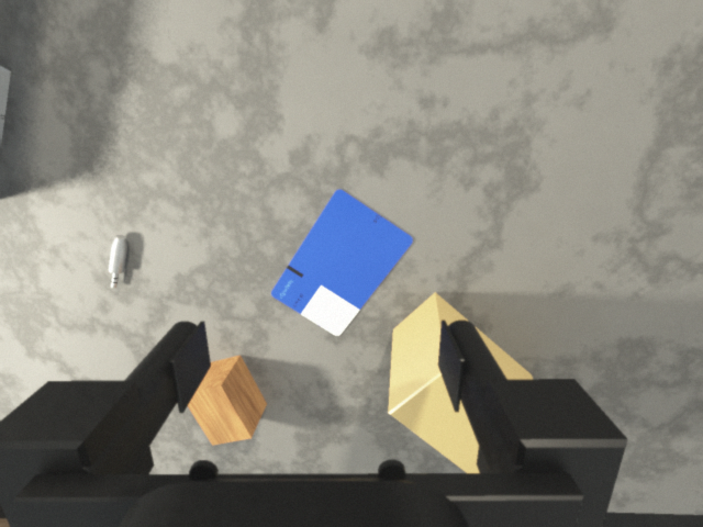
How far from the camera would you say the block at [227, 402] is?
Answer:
256 mm
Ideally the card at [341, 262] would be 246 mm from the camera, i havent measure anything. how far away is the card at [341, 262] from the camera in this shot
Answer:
241 mm
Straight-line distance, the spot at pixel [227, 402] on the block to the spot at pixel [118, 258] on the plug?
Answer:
117 mm
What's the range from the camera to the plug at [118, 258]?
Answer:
252 mm
